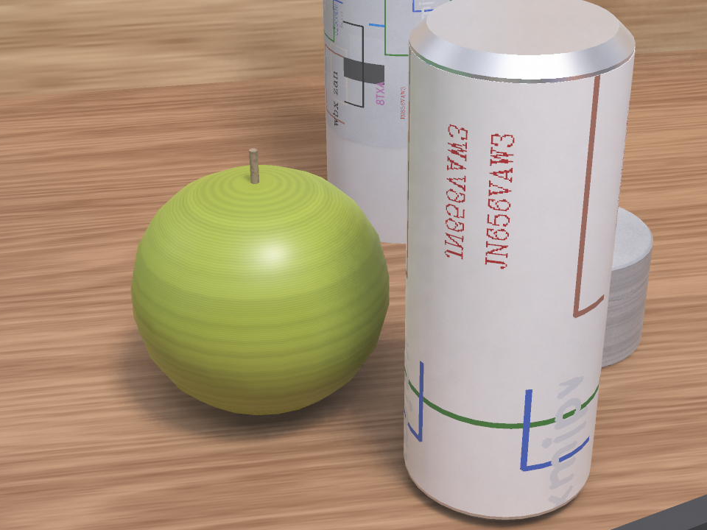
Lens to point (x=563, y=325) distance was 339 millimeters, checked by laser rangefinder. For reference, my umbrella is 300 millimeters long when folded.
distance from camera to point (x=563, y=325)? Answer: 339 millimeters.
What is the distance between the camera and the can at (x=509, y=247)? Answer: About 324 millimeters.
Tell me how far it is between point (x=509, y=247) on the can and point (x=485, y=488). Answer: About 80 millimeters.
